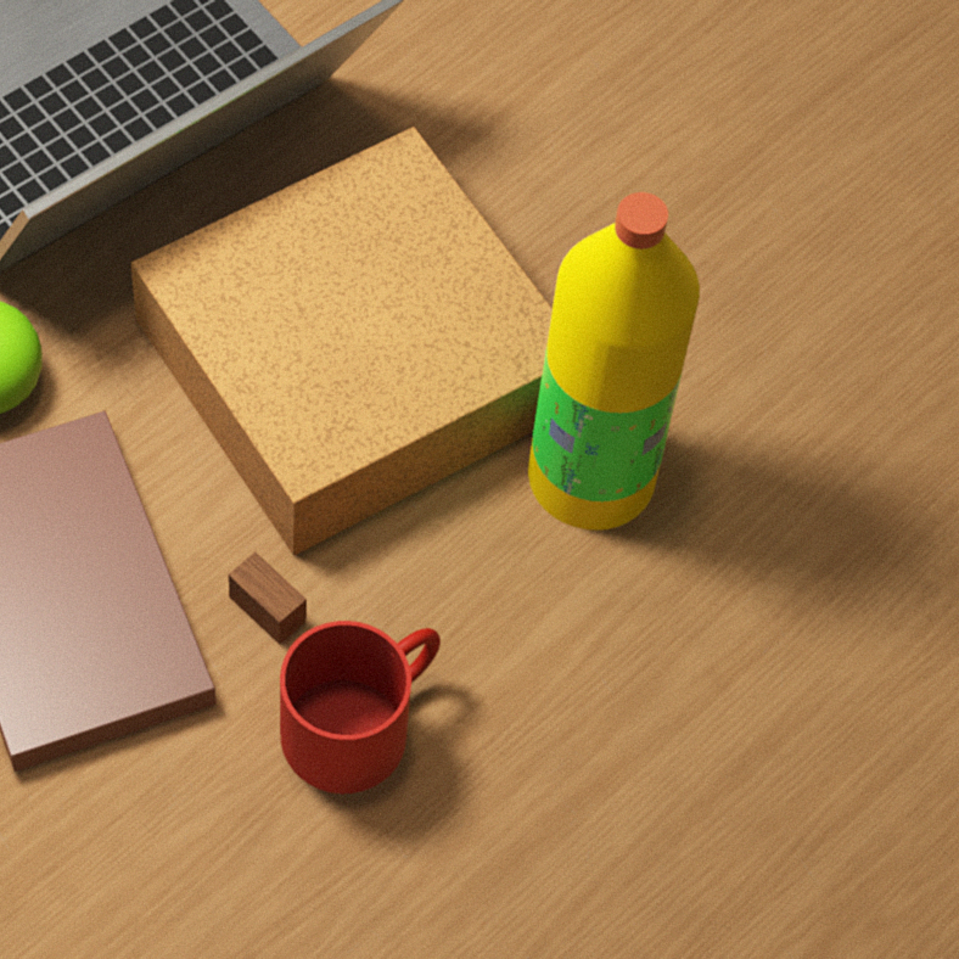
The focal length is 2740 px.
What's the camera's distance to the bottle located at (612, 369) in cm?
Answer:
169 cm
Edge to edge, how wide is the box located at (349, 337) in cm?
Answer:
24 cm
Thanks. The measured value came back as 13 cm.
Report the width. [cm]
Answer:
13 cm
